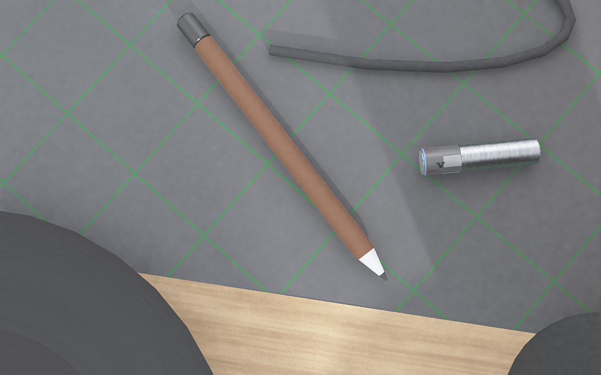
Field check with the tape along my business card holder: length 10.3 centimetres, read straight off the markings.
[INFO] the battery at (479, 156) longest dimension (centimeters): 4.6
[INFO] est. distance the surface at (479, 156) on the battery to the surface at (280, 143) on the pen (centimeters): 7.6
